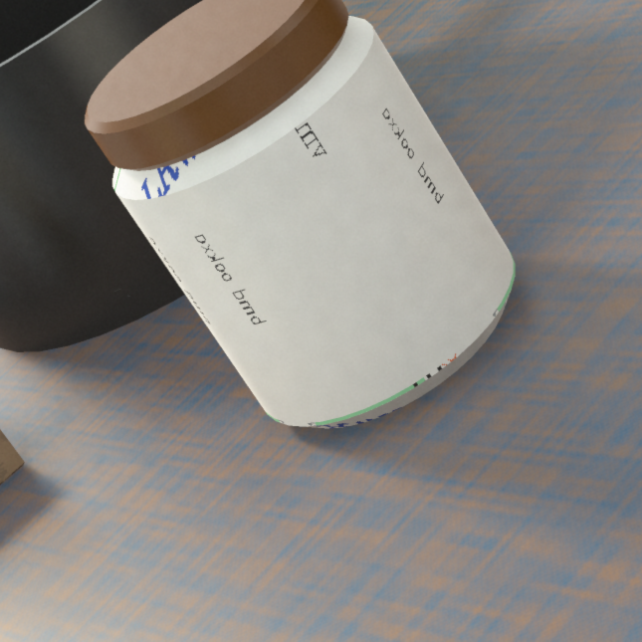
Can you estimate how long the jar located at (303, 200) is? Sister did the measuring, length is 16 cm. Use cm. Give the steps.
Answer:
True size = 16.0 cm, as given
No estimate is needed, so the answer is 16.0 cm.
